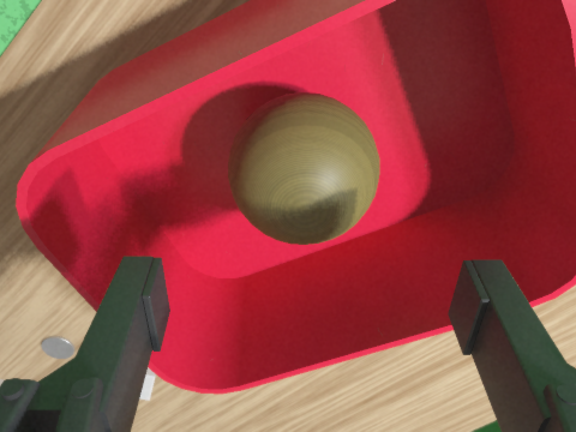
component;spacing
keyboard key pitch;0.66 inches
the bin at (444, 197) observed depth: 11 inches
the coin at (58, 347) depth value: 13 inches
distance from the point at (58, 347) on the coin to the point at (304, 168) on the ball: 10 inches
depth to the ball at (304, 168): 8 inches
